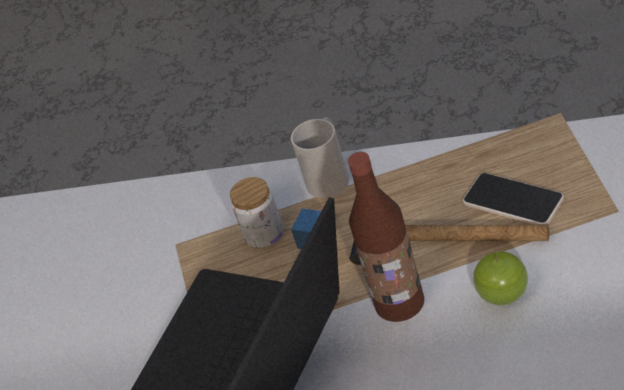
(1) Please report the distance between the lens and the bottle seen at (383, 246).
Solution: About 2.03 m.
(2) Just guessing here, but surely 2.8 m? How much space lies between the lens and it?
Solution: About 2.03 m.
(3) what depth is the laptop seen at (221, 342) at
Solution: About 2.18 m.
